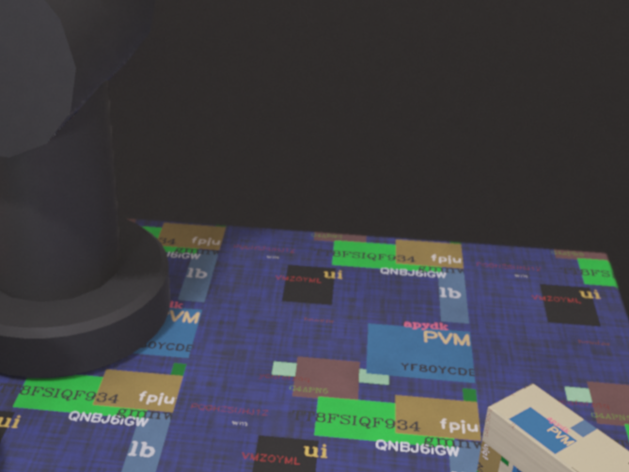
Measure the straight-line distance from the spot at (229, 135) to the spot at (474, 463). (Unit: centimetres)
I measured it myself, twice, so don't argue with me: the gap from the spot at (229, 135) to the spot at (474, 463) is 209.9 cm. 209.9 cm.
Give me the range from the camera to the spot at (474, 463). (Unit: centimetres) 48.8 cm.
